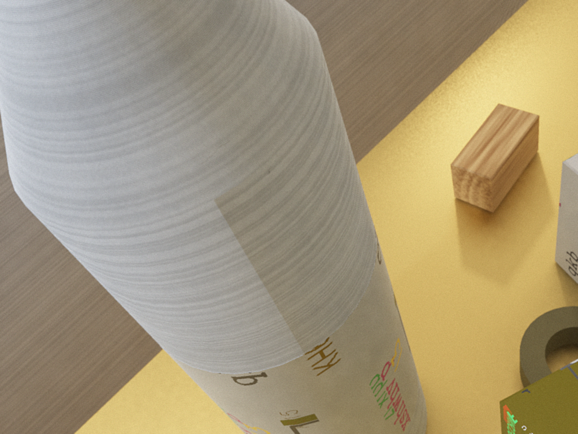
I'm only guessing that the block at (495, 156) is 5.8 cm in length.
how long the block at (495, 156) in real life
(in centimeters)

6.6

